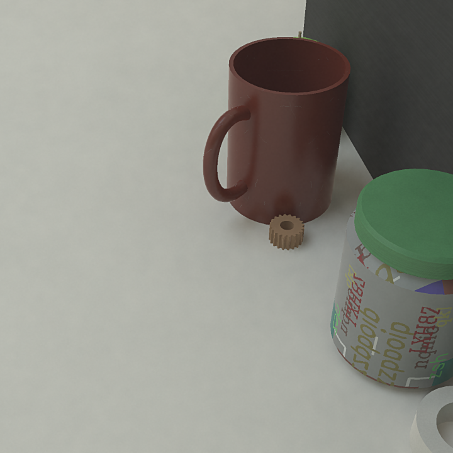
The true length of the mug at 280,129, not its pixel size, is 13.5 cm.
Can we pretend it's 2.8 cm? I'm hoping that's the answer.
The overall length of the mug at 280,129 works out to 13.5 cm.
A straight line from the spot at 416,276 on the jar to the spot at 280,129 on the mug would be 15.2 cm long.
